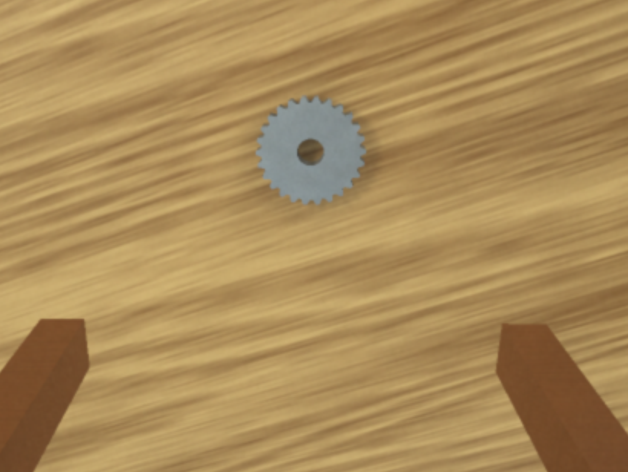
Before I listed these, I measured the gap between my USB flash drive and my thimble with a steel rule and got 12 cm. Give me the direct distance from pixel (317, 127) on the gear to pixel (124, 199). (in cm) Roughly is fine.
Looks like 10 cm.
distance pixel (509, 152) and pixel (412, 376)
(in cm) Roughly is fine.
Straight line: 12 cm.
